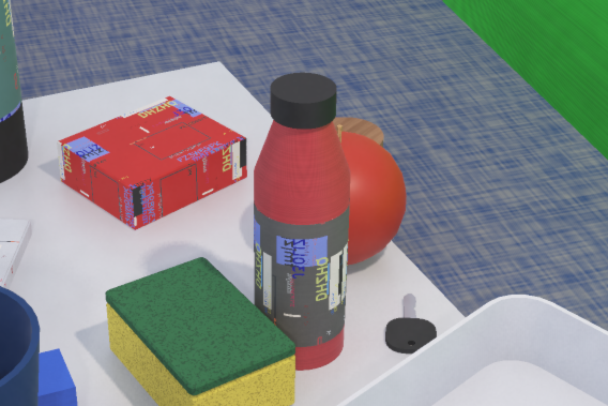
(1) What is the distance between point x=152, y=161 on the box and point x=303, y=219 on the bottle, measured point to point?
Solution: about 18.6 centimetres
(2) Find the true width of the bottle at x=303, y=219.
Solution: about 4.4 centimetres
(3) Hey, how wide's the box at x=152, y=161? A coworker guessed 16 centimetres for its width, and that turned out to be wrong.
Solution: about 9.9 centimetres
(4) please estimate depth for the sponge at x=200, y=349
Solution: about 59.1 centimetres
